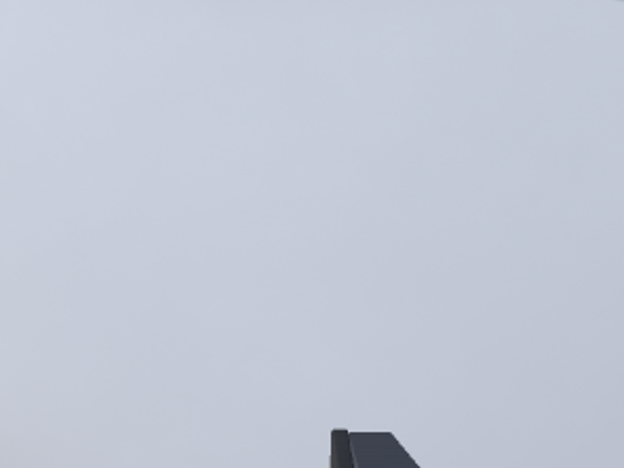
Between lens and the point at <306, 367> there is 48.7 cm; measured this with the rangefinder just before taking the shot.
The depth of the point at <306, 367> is 48.7 cm.
